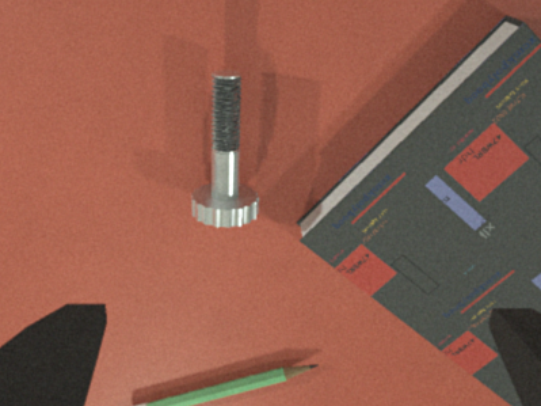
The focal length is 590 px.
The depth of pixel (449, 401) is 43.3 centimeters.
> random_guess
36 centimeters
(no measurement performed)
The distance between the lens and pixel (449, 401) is 43.3 centimeters.
